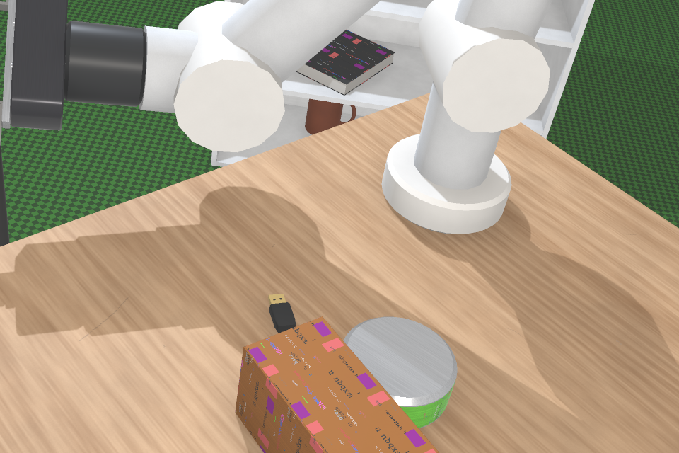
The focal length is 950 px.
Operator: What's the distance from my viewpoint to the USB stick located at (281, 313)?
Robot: about 0.728 metres
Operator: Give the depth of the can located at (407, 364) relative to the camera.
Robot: about 0.672 metres
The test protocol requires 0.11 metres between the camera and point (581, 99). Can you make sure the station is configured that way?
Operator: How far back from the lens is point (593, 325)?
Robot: about 0.786 metres
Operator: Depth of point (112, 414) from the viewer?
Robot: about 0.643 metres
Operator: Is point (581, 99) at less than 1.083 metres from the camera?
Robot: no
